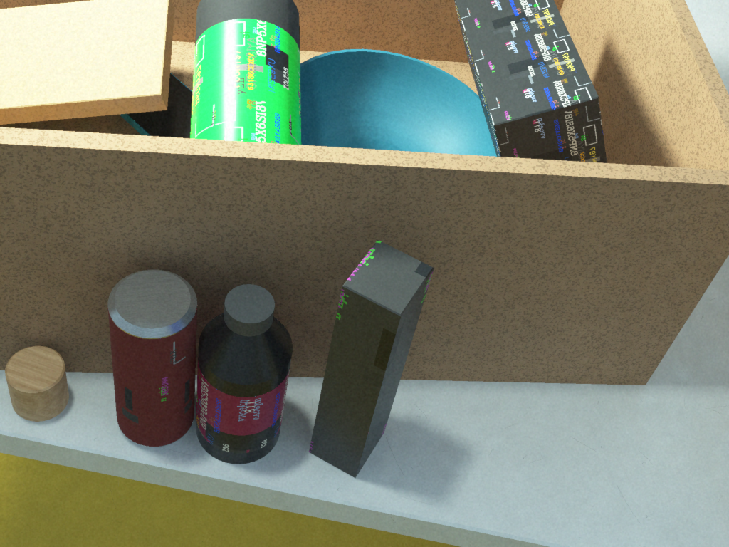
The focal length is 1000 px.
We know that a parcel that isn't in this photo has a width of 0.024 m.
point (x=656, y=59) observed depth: 0.76 m.
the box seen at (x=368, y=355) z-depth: 0.59 m.
